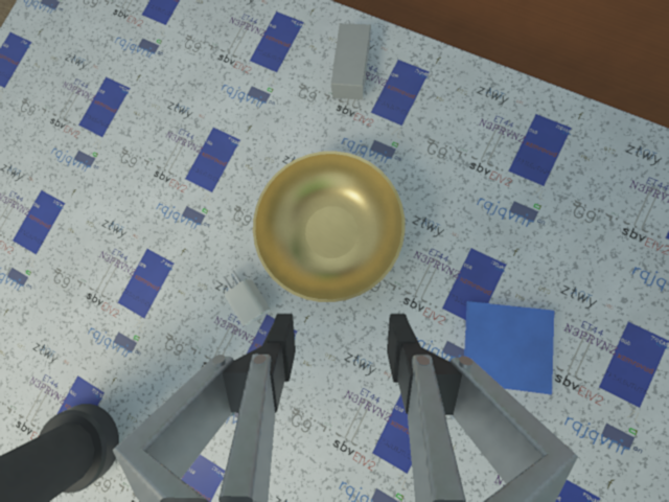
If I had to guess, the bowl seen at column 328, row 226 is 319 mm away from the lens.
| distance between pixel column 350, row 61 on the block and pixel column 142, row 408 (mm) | 480 |
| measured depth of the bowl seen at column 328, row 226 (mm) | 337 |
